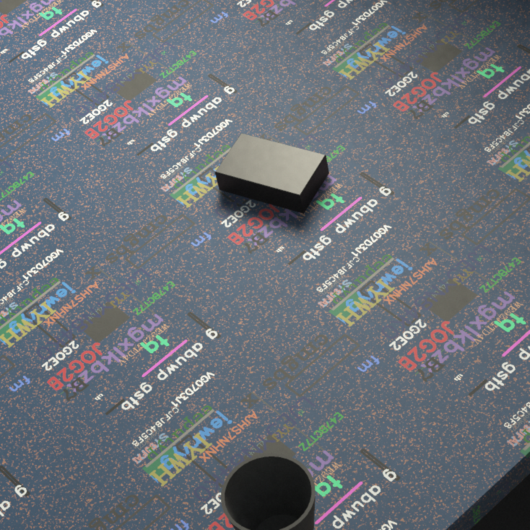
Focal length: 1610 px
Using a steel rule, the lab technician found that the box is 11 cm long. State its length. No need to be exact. 11 cm
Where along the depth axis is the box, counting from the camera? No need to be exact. 173 cm
